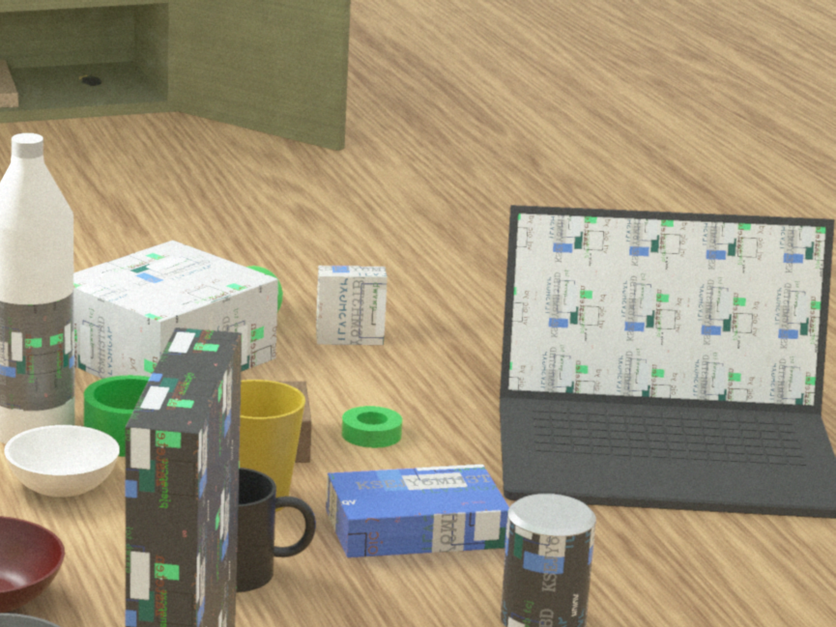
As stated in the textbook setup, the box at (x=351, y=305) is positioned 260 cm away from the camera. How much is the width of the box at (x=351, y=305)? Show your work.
Depth: about 260.0 cm (your figure)
Edge pixels: (317, 305), (385, 306)
Span in pixels = sqrt((385 - 317)^2 + (306 - 305)^2) = 68 px
Focal length: about 2330 px
True span = depth * span in pixels / focal length = 260.0 * 68 / 2330 = 7.6 cm
